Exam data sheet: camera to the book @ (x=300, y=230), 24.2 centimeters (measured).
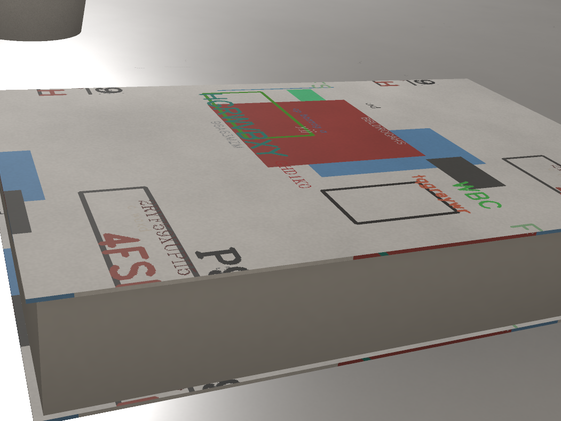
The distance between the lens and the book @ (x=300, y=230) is 24.2 centimeters.
